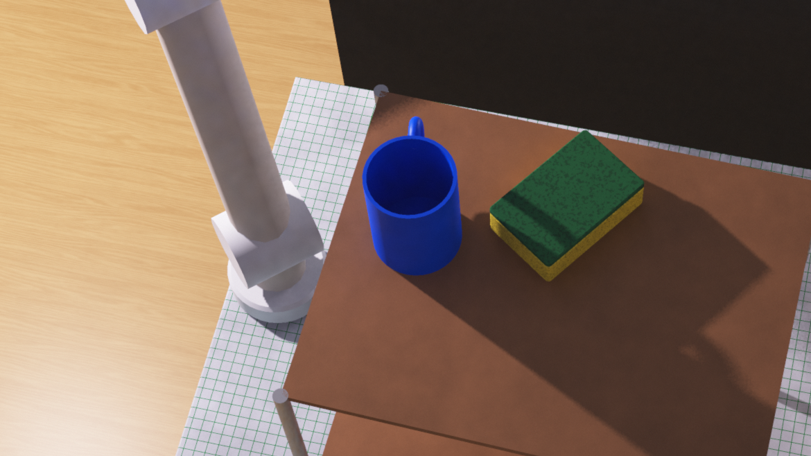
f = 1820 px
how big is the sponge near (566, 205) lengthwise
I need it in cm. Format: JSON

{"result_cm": 11}

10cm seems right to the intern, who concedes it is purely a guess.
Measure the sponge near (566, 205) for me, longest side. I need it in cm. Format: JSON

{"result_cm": 11}

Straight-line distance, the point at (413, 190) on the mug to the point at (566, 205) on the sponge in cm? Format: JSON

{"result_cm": 13}

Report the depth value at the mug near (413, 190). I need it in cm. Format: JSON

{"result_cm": 147}

